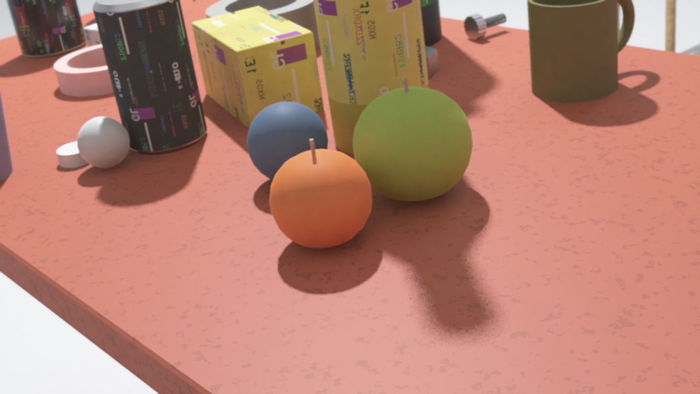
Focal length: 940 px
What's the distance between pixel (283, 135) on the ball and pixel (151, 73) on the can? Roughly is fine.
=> 15 centimeters.
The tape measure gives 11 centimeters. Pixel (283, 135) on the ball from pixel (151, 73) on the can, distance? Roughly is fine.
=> 11 centimeters.
